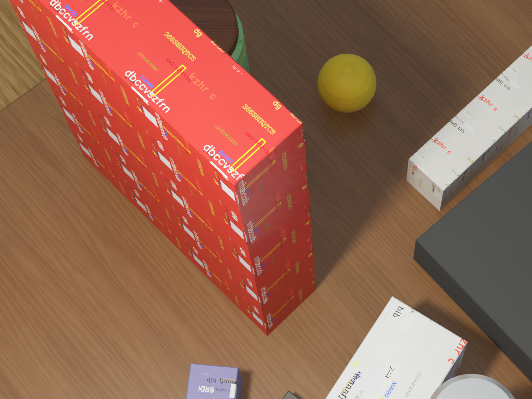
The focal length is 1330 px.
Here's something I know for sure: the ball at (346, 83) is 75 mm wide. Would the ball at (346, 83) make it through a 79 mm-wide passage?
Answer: yes
